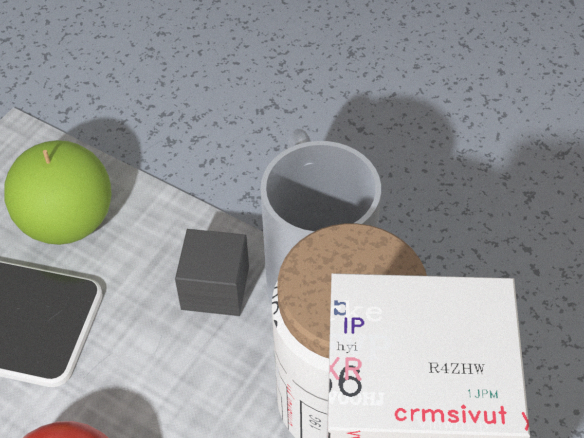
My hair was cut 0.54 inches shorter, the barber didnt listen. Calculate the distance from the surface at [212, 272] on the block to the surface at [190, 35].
9.6 inches
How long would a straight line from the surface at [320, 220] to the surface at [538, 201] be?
6 inches
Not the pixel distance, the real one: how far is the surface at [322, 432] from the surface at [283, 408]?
1.2 inches
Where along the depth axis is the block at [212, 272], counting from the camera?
24.1 inches
